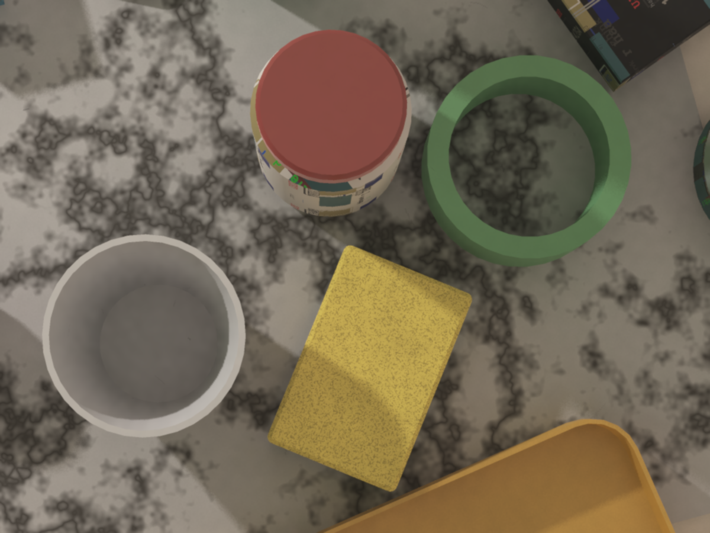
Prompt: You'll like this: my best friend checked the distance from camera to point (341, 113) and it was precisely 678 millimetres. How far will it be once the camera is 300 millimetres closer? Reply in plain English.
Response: It works out to 378 millimetres.

